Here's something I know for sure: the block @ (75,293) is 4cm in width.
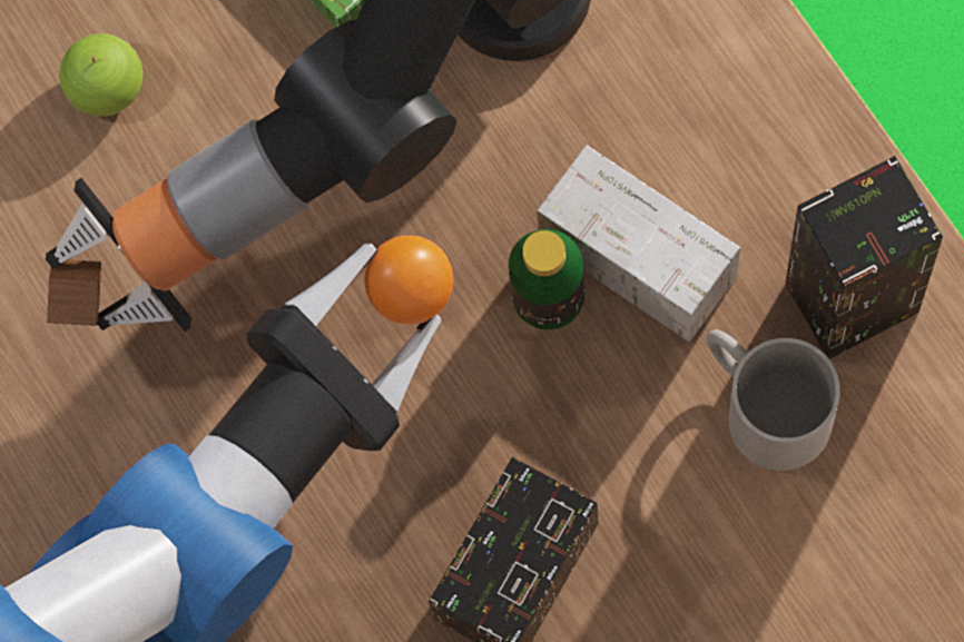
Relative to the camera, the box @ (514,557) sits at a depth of 242cm.
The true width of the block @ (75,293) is 4cm.
